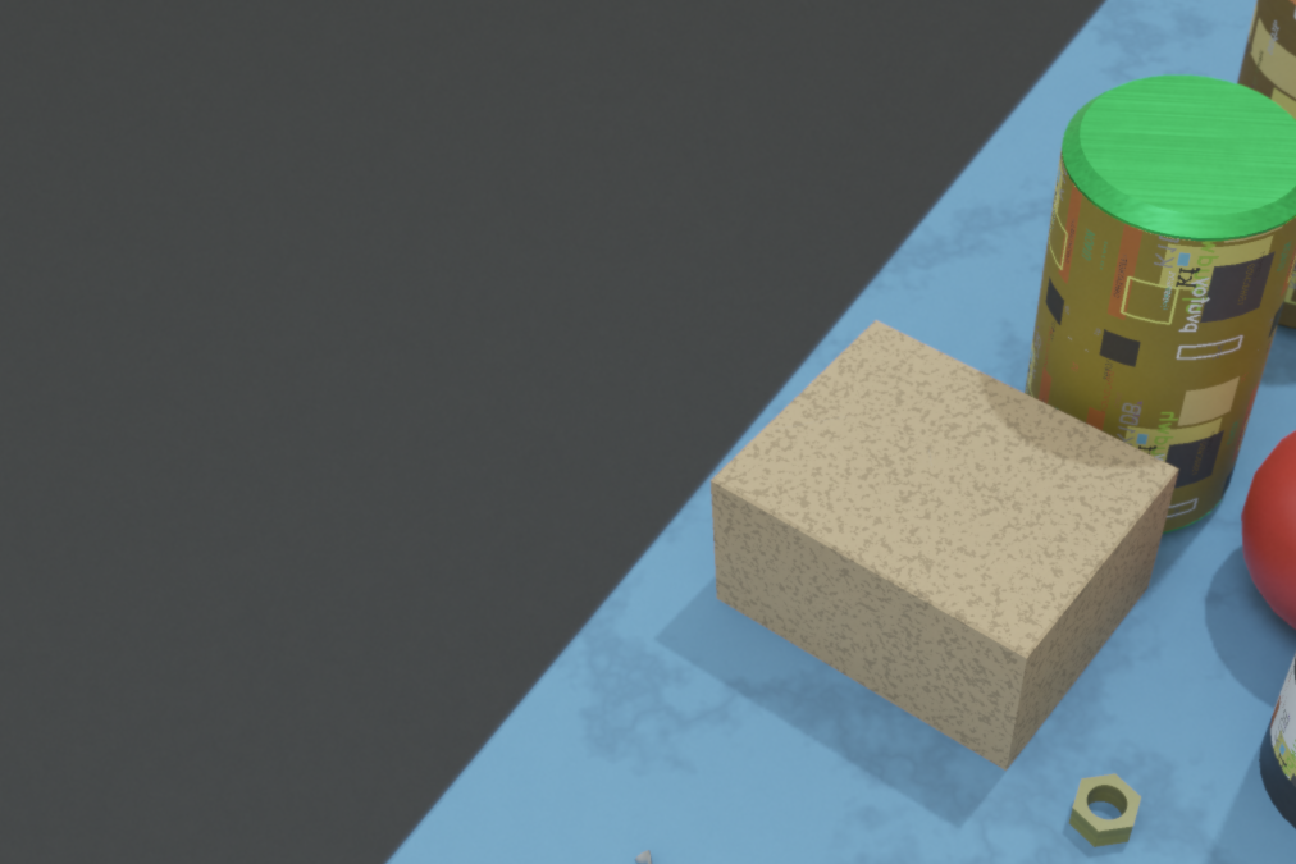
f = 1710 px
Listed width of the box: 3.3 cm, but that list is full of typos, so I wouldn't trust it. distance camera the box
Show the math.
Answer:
True span ≈ 11.2 cm
Endpoints: (767, 426), (1112, 632)
Span in pixels = √((1112 - 767)² + (632 - 426)²) = 402 px
Depth = focal length · true span / span in pixels = 1710 · 11.2 / 402 = 47.6 cm
